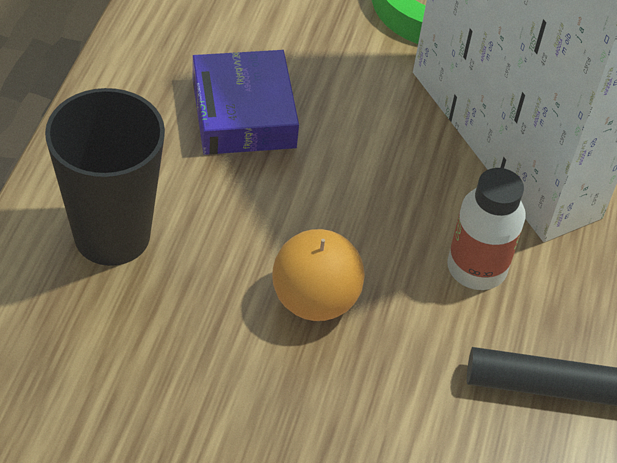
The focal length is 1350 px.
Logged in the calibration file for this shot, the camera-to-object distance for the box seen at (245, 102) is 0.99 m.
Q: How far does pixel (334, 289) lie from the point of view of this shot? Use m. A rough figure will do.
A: 0.87 m.
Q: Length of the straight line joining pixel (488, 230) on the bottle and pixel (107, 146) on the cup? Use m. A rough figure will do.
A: 0.26 m.
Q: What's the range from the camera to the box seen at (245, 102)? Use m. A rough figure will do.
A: 0.99 m.
